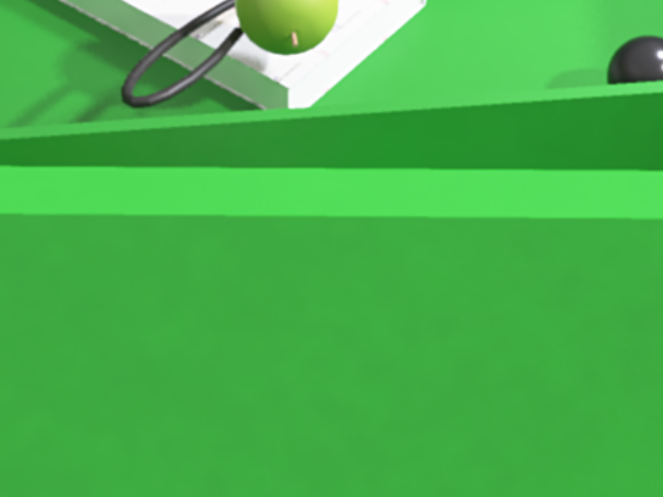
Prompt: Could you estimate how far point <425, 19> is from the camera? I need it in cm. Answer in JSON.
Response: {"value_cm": 180.8}

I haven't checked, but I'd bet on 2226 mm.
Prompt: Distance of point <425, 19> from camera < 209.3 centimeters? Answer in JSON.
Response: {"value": true}

